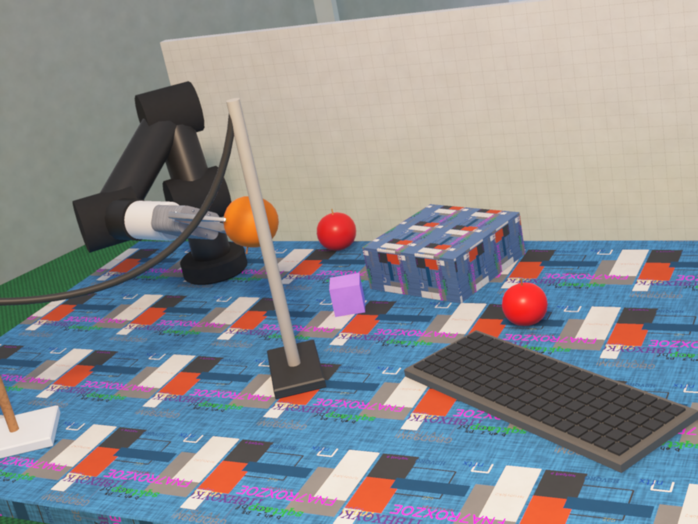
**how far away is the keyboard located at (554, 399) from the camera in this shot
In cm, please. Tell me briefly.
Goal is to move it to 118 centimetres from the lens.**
The depth is 125.4 centimetres.

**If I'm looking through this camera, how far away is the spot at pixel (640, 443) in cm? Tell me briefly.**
I'd estimate 114.3 centimetres.

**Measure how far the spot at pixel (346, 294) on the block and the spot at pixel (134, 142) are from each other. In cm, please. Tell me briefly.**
It's about 45.7 centimetres.

